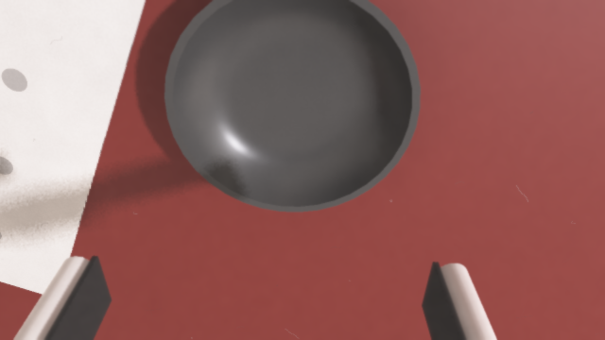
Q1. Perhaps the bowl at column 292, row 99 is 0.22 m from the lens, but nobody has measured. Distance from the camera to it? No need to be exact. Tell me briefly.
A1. Somewhere near 0.18 m.

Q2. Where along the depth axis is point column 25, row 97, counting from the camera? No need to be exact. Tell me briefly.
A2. About 0.18 m.

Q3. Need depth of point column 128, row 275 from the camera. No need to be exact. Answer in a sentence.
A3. It's about 0.24 m away.

